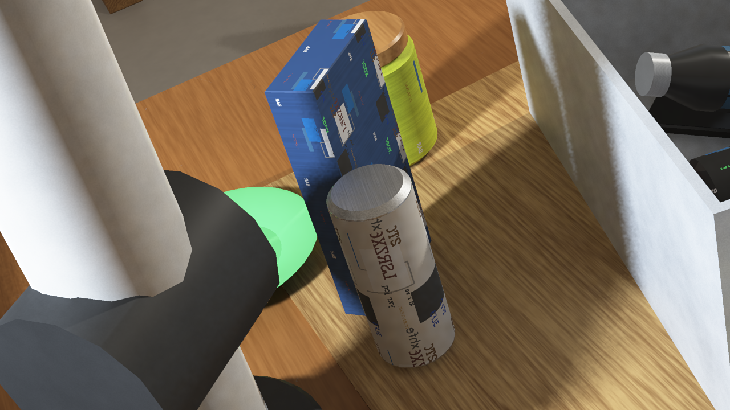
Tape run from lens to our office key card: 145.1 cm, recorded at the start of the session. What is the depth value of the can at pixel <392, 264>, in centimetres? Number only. 72.8
